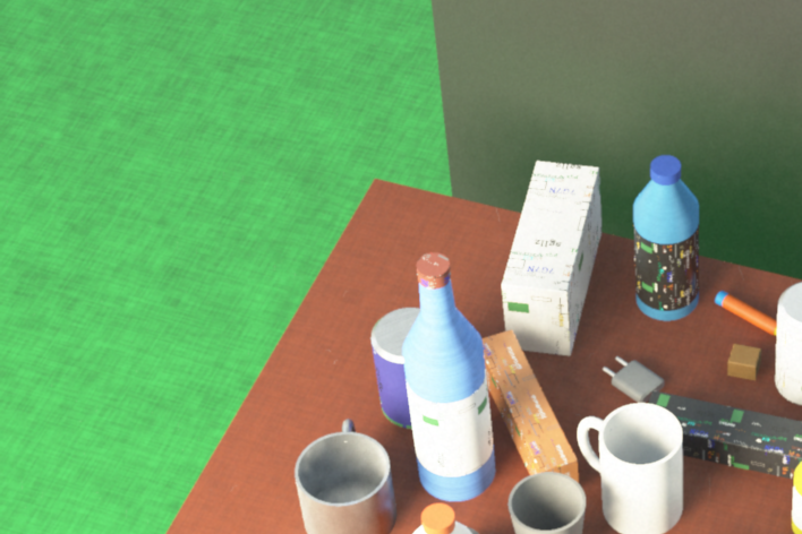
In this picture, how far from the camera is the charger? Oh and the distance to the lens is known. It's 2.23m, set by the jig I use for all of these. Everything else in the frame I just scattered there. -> 2.23m.
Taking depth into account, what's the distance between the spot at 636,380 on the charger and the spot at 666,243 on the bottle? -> About 0.13m.
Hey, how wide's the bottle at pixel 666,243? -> About 0.06m.
